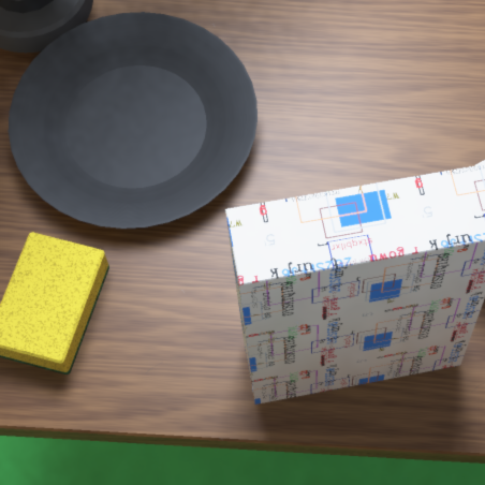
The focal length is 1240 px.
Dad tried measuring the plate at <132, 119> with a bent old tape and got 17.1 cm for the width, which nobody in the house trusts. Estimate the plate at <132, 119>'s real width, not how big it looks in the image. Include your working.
Depth ~ 118.6 cm
Edges: (9, 120), (256, 120)
Size in the image = 256 - 9 = 247 px
Actual size = depth * size in the image / focal length = 118.6 * 247 / 1240 = 23.6 cm
